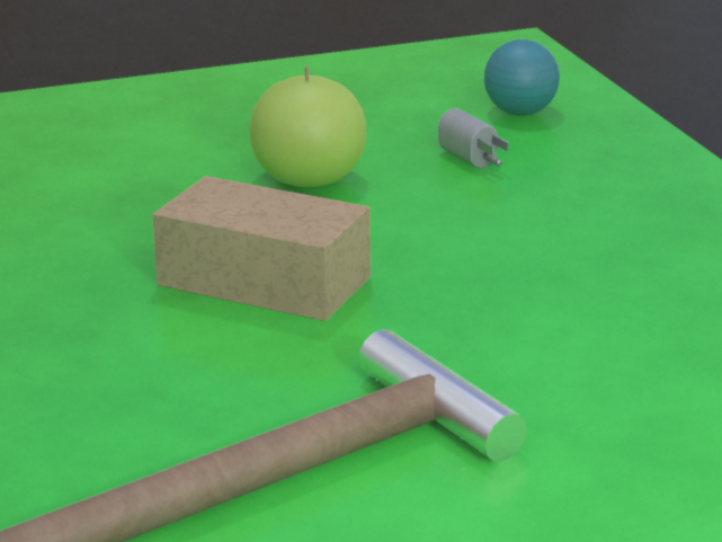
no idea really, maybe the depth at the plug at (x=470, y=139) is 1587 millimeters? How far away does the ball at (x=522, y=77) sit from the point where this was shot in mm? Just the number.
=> 1279
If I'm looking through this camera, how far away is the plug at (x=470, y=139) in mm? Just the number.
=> 1211
